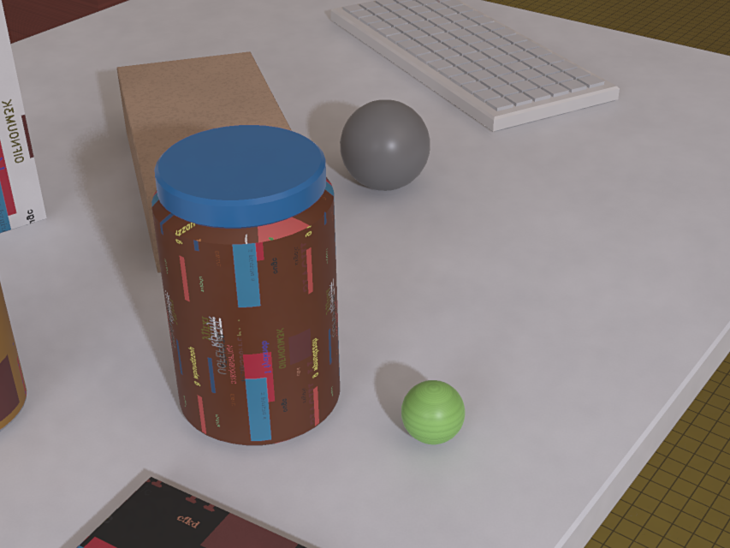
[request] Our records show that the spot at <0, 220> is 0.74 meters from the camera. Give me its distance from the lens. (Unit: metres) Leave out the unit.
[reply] 0.74
